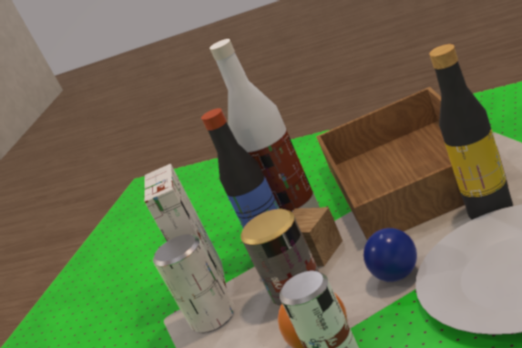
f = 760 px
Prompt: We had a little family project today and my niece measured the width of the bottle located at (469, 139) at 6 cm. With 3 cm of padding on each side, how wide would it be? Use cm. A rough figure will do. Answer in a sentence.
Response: That comes to 12 cm.

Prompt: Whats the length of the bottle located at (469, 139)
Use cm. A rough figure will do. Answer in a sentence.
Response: The true length of the bottle located at (469, 139), not its pixel size, is 23 cm.

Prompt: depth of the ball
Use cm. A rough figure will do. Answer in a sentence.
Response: The camera is separated from the ball by 93 cm.

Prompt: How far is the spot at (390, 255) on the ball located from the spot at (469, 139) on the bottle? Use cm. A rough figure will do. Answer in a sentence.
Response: The vector from the spot at (390, 255) on the ball to the spot at (469, 139) on the bottle has a length of 18 cm.

